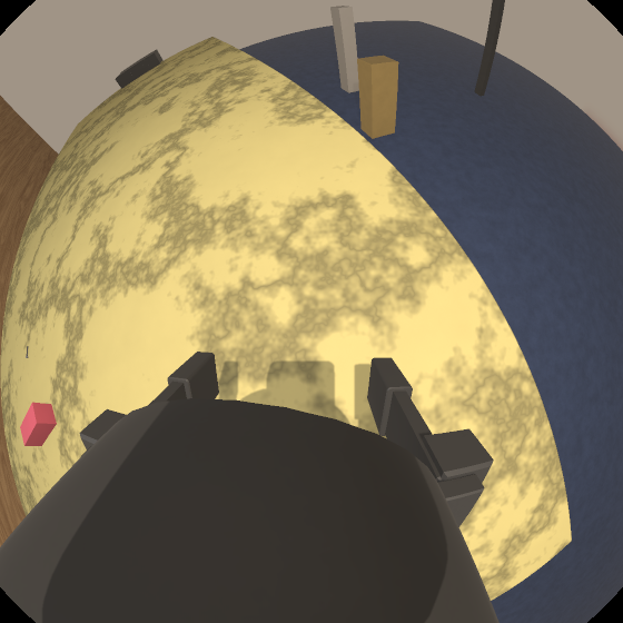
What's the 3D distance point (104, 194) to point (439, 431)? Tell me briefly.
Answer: I'd say 20.8 inches.
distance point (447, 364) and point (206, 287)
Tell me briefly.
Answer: Approximately 7.6 inches.
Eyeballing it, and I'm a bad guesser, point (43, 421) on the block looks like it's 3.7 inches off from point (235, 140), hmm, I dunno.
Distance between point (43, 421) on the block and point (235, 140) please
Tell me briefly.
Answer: About 16.9 inches, straight-line.
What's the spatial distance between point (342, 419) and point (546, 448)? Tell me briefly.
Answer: About 6.6 inches.
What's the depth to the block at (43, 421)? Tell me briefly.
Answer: About 6.9 inches.
